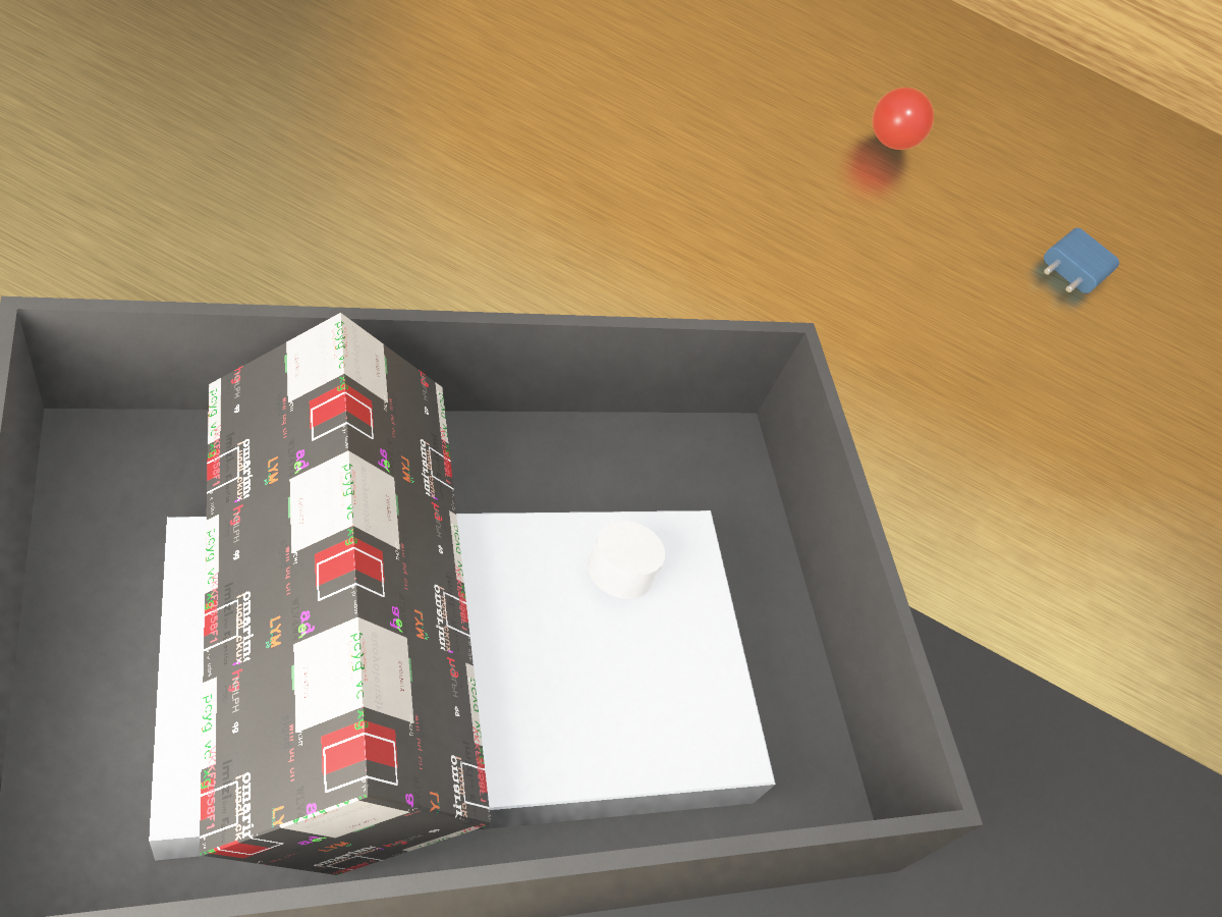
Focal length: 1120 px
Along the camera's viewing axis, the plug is 77.5 centimeters out.
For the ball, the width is 4.1 centimeters.
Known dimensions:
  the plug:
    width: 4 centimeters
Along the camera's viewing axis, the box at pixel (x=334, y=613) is 40.7 centimeters out.
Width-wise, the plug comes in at 4 centimeters.
